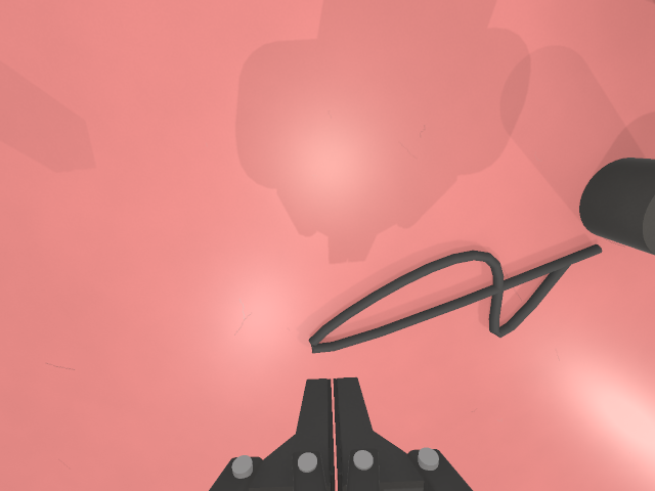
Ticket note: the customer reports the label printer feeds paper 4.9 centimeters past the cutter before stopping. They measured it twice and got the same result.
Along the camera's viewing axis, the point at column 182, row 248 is 14.7 centimeters out.
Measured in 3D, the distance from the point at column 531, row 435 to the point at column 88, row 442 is 25.8 centimeters.
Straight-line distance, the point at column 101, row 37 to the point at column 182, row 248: 8.5 centimeters.
